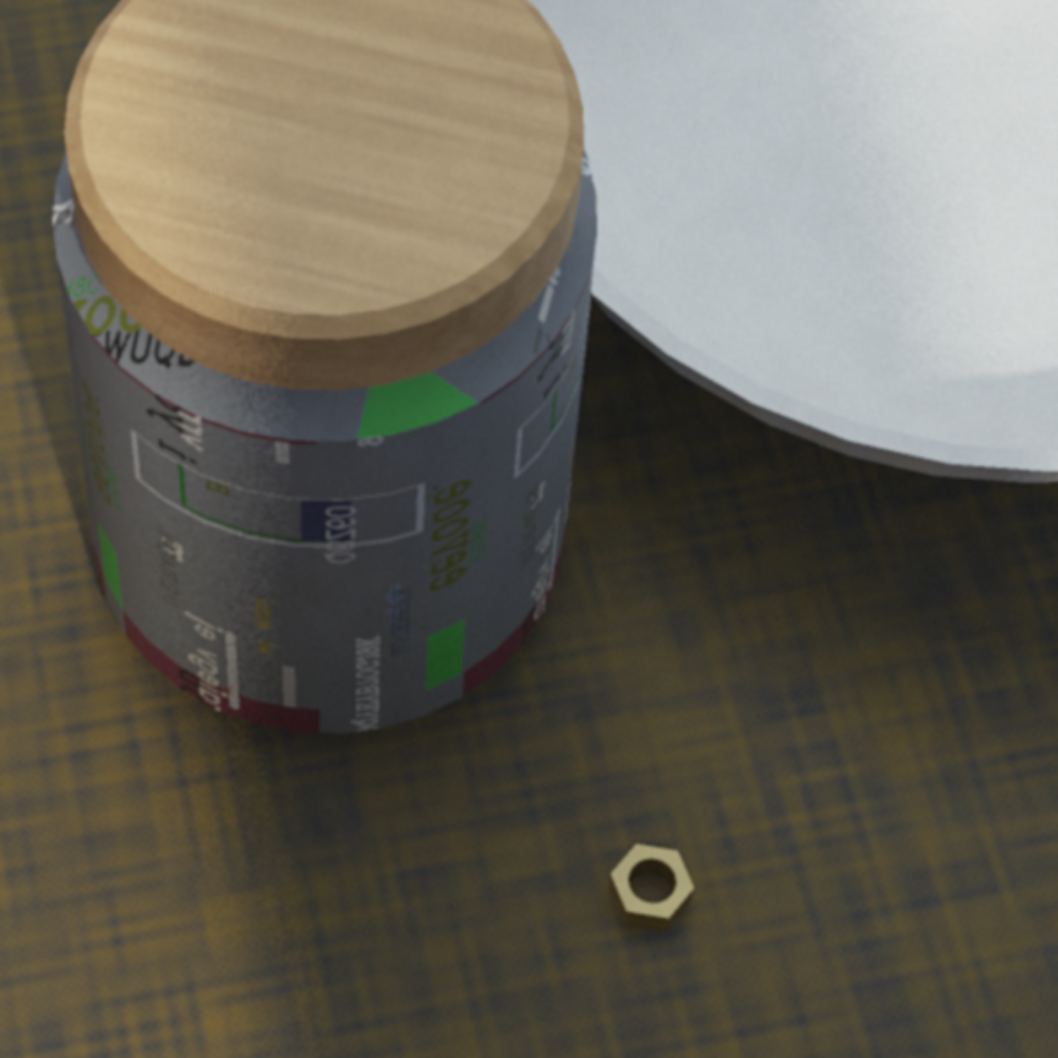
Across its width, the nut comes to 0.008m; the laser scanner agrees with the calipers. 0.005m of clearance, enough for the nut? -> no
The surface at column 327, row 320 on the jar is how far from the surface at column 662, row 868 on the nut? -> 0.083m
